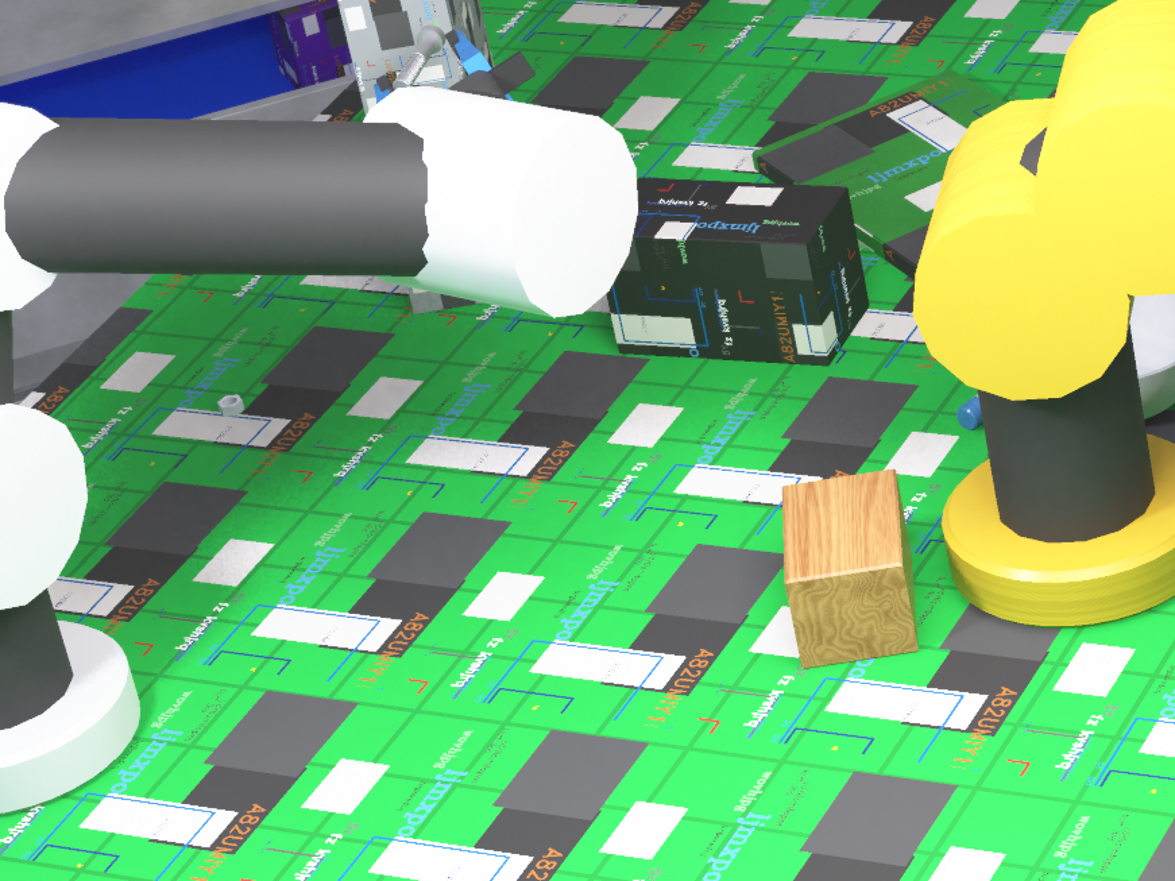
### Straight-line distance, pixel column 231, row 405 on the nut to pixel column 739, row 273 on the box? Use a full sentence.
The segment joining pixel column 231, row 405 on the nut and pixel column 739, row 273 on the box has a length of 31 cm.

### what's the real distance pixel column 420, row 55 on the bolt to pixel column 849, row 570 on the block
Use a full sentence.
The Euclidean distance from pixel column 420, row 55 on the bolt to pixel column 849, row 570 on the block measures 45 cm.

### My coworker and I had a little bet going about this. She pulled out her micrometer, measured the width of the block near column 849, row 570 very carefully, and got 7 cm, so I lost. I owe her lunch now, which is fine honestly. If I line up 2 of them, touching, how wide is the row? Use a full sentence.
That comes to 14 cm.

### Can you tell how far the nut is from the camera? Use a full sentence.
The range from the camera to the nut is 287 cm.

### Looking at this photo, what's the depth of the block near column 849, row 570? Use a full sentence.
The block near column 849, row 570 has a depth from the camera of 250 cm.

